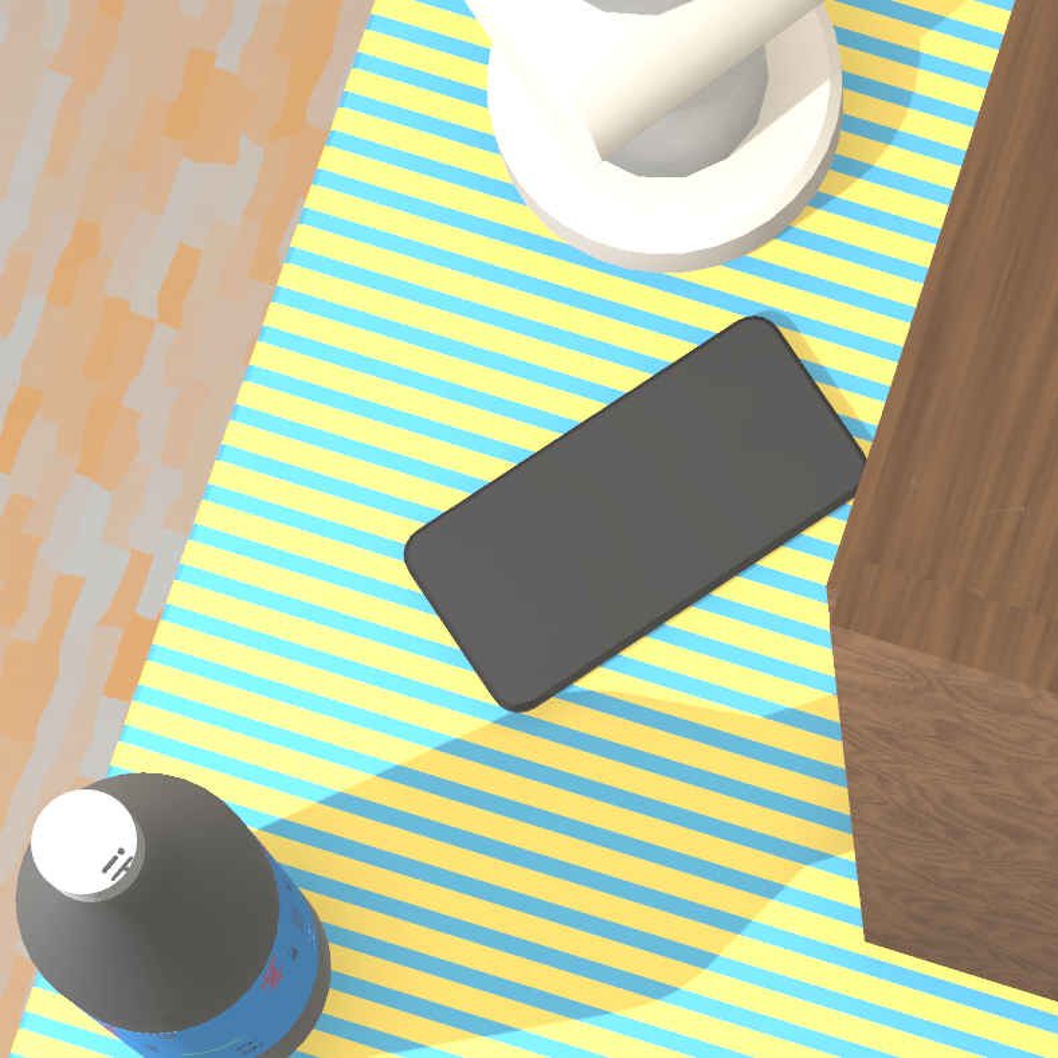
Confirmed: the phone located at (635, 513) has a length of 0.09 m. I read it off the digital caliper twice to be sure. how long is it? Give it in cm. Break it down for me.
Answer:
True span: about 9.0 cm (from the question)
Answer: 9.0 cm
